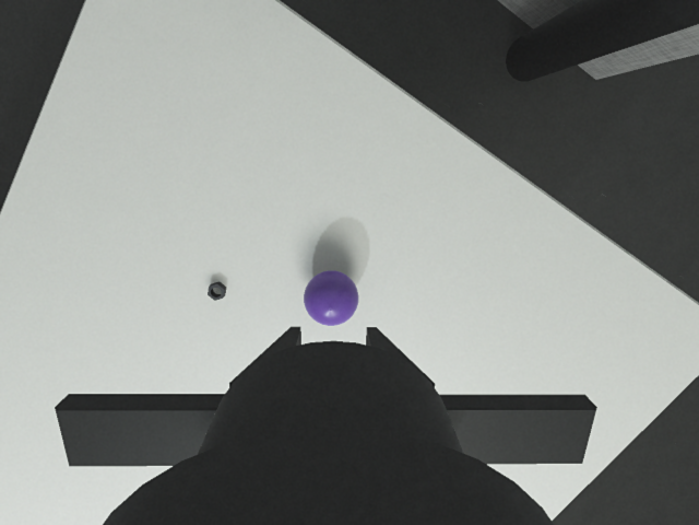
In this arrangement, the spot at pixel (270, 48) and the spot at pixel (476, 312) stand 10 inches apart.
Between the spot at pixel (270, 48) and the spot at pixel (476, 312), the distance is 10 inches.
